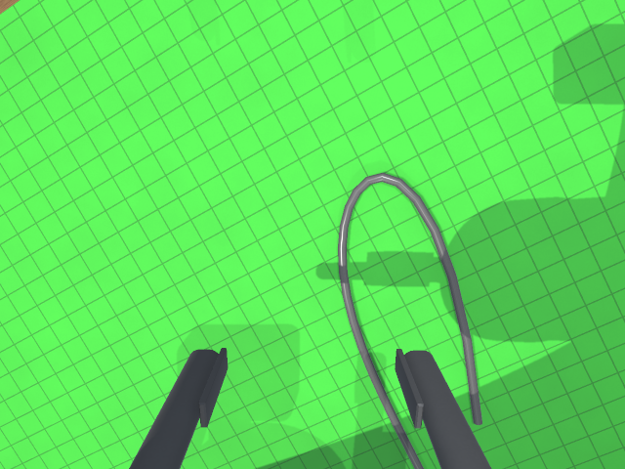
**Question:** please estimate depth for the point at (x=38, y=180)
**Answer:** 0.236 m

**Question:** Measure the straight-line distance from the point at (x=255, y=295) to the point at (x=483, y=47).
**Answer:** 0.195 m

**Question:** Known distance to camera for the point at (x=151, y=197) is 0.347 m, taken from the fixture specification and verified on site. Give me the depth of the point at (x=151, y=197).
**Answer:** 0.347 m

